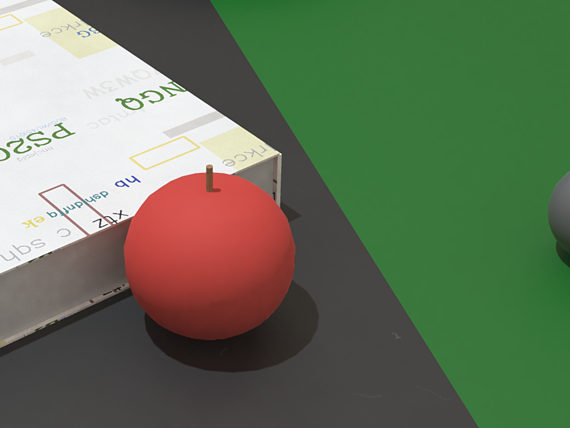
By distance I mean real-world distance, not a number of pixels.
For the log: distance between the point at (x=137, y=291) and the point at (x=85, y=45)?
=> Straight line: 17.3 cm.
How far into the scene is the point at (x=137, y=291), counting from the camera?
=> It's about 48.4 cm away.
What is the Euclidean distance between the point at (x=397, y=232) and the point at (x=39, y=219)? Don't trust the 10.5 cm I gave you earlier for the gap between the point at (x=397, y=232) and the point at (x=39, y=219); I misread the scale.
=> 14.9 cm or so.
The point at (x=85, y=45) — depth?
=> 61.8 cm.
